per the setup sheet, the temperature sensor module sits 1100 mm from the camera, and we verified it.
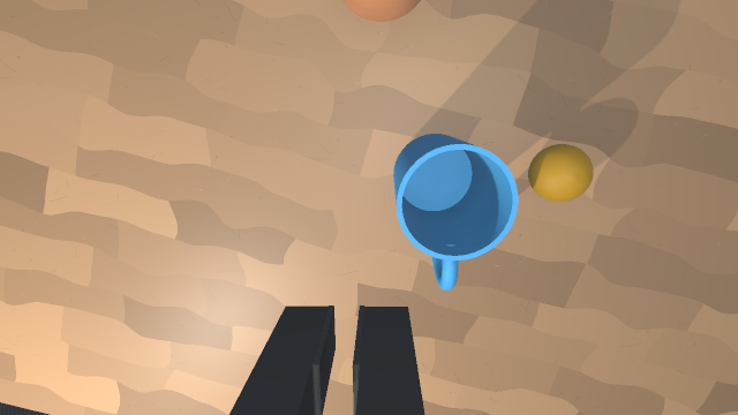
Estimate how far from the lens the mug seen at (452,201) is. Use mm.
about 297 millimetres
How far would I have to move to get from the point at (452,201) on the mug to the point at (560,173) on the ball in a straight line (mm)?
about 81 millimetres
